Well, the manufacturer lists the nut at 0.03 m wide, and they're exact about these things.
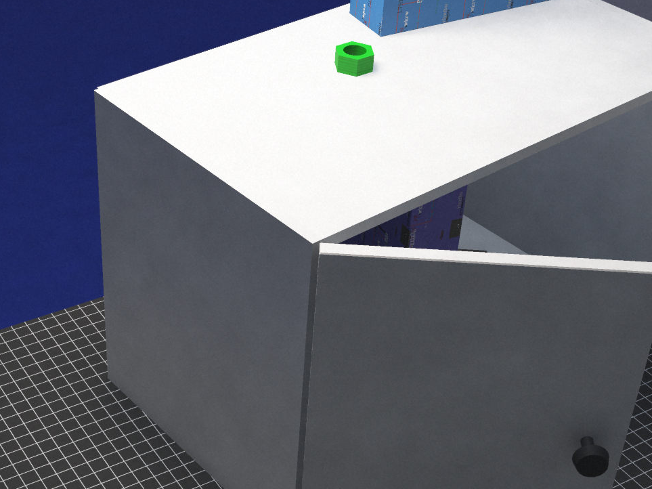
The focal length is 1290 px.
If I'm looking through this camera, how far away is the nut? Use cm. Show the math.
Real size = 3.0 cm (your figure)
Edge pixels: (335, 57), (373, 60)
Size in pixels = √((373 − 335)² + (60 − 57)²) = 38 px
Distance from the camera = focal length × real size / size in pixels = 1290 × 3.0 / 38 = 101.8 cm
